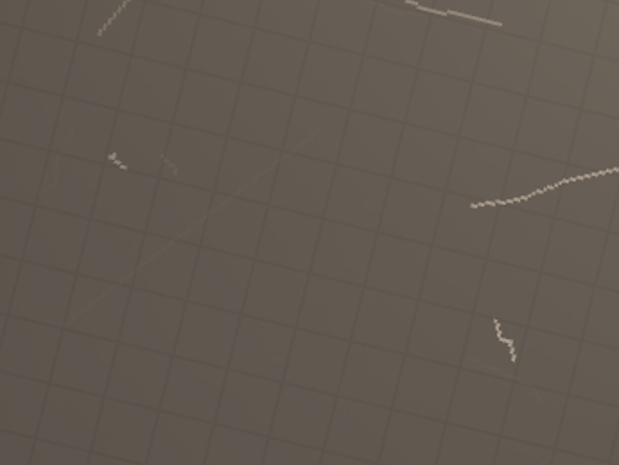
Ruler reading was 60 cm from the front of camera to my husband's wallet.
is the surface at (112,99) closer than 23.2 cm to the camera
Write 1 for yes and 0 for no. 1
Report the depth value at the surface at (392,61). 18.9 cm
